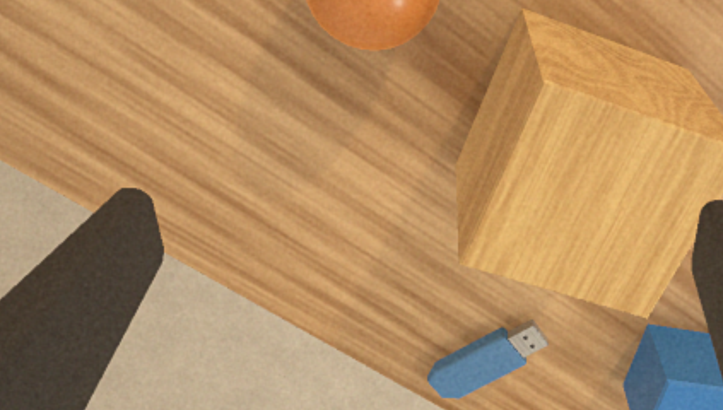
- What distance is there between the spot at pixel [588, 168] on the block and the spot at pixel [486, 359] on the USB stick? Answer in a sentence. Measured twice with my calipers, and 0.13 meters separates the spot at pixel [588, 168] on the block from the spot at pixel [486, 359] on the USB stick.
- I get 0.13 meters.
